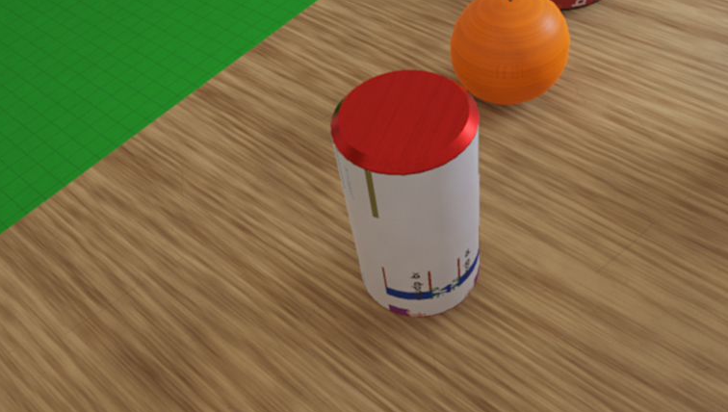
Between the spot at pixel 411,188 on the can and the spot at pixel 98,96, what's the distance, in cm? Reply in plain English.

Straight-line distance, the spot at pixel 411,188 on the can to the spot at pixel 98,96: 166.6 cm.

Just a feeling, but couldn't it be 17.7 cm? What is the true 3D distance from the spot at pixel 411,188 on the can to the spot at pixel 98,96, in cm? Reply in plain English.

A string stretched from the spot at pixel 411,188 on the can to the spot at pixel 98,96 would measure 166.6 cm.

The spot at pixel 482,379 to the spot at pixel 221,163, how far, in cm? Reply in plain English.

The distance from the spot at pixel 482,379 to the spot at pixel 221,163 is 23.1 cm.

